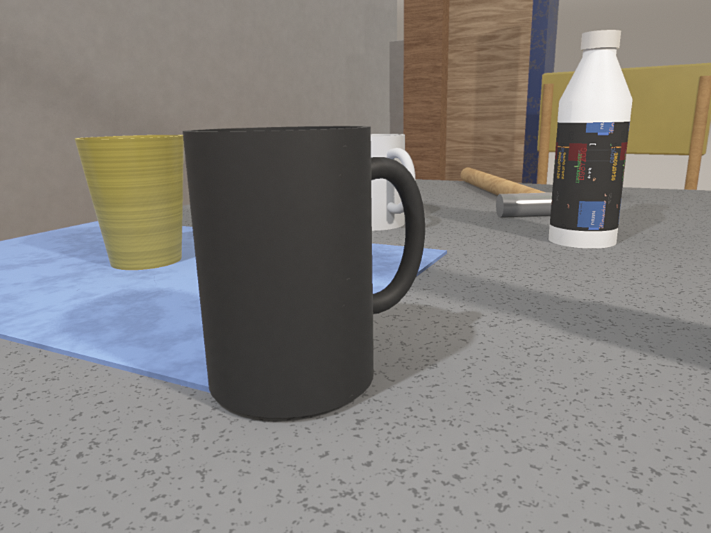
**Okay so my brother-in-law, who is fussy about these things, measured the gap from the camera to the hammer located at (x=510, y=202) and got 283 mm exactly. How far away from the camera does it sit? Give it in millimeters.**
283 mm

